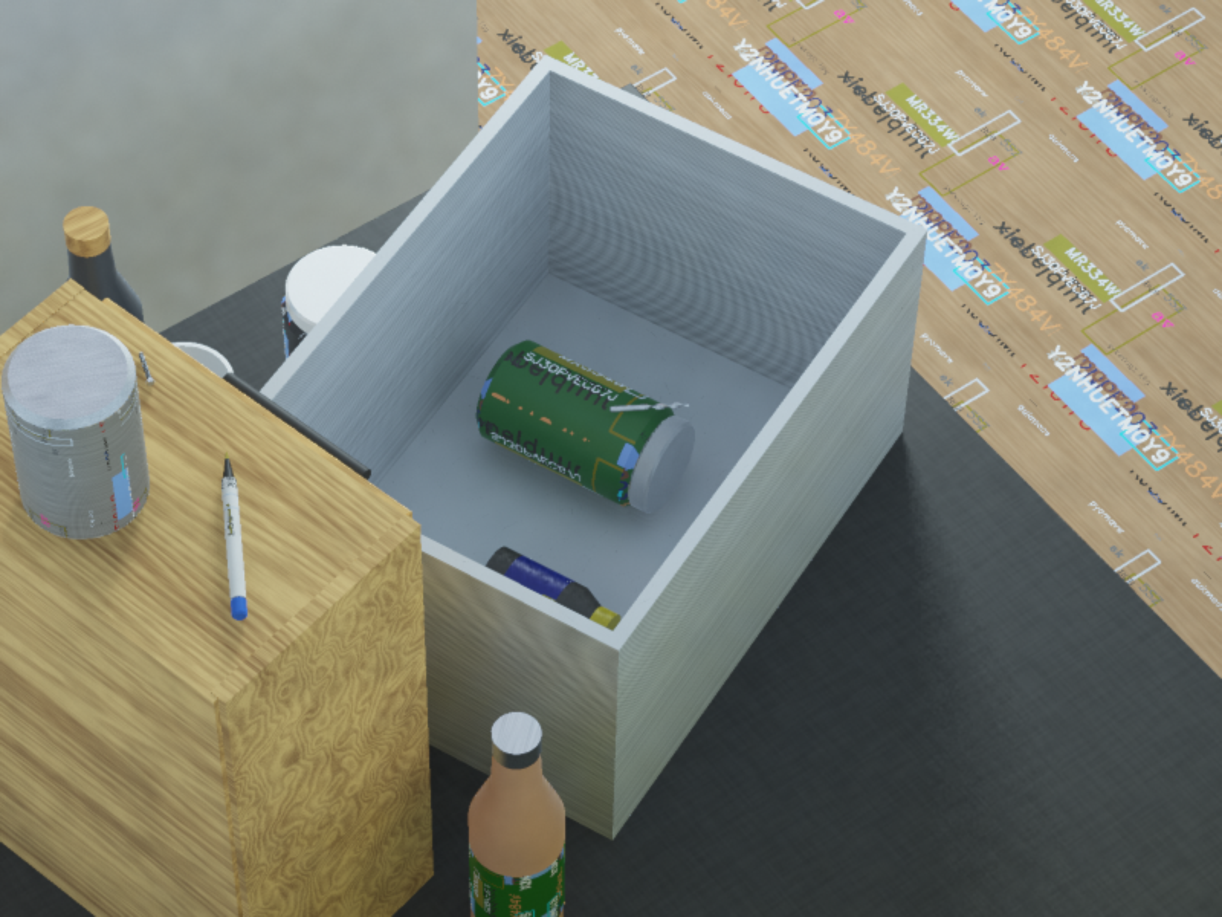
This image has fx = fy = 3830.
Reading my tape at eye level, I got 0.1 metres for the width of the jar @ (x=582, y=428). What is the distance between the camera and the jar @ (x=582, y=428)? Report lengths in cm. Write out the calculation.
Physical span = 10.0 cm (from the question)
Endpoints: (561, 476), (608, 378)
Span in pixels = sqrt((608 - 561)^2 + (476 - 378)^2) = 109 px
Depth = focal length * physical span / span in pixels = 3830 * 10.0 / 109 = 351.4 cm
